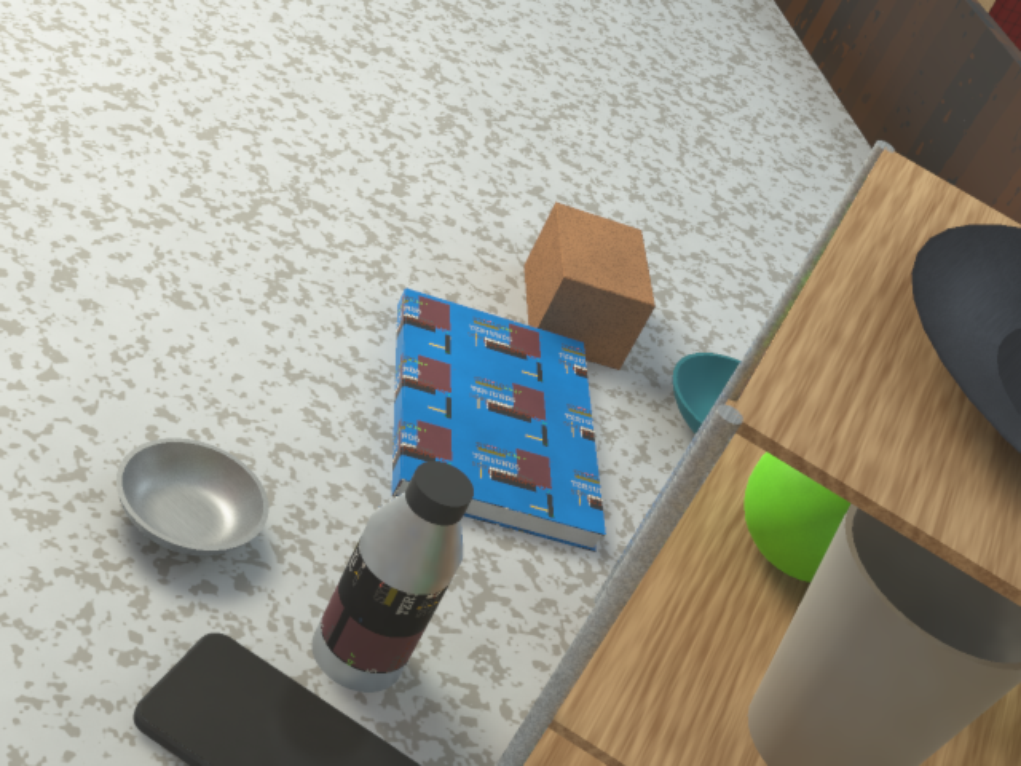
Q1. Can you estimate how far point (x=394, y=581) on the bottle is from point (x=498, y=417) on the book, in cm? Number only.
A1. 25.4

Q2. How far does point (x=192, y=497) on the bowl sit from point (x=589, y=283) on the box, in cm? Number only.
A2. 33.5

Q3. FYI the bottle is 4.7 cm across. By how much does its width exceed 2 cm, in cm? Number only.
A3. 2.7

